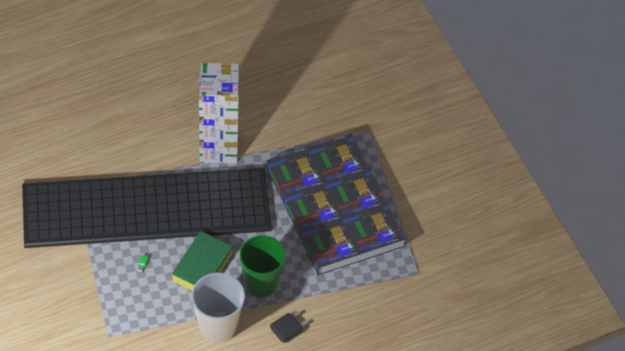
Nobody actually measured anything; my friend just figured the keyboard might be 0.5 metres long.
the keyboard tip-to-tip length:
0.4 metres
